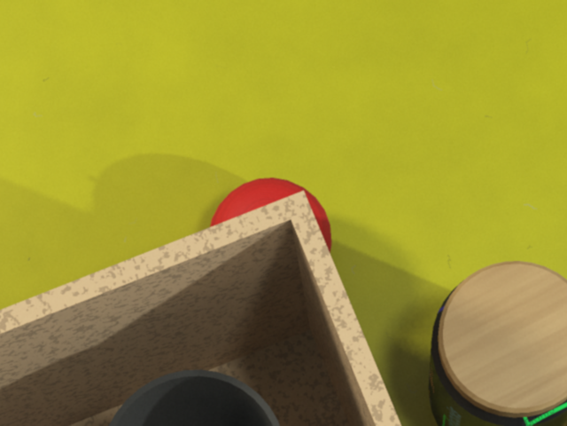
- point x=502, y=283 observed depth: 103 centimeters
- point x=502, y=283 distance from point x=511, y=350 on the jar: 3.3 centimeters
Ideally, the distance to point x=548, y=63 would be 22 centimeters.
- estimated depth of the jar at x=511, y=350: 102.1 centimeters
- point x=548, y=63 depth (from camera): 120.4 centimeters
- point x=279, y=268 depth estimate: 102.6 centimeters
